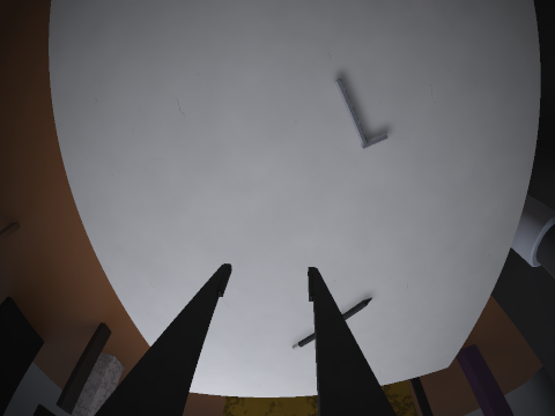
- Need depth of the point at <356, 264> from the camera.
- roughly 24.2 centimetres
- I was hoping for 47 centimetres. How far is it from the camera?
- roughly 24.2 centimetres
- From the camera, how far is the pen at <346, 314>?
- roughly 26.7 centimetres
